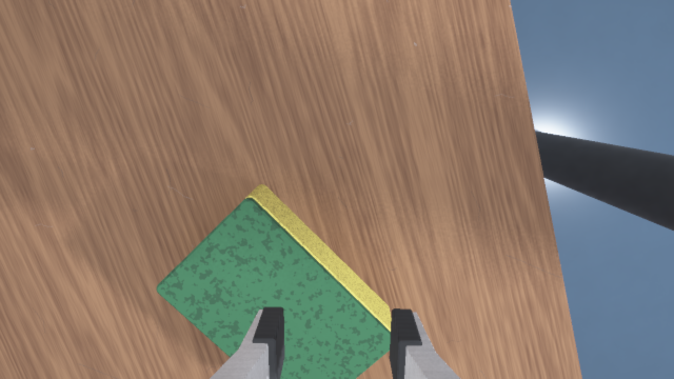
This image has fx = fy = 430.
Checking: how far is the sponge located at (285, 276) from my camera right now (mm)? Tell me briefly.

The camera is separated from the sponge located at (285, 276) by 215 millimeters.

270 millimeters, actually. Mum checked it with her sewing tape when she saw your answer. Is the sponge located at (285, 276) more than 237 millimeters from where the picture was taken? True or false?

true

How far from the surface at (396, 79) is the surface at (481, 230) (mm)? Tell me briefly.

Straight-line distance, the surface at (481, 230) to the surface at (396, 79): 123 millimeters.

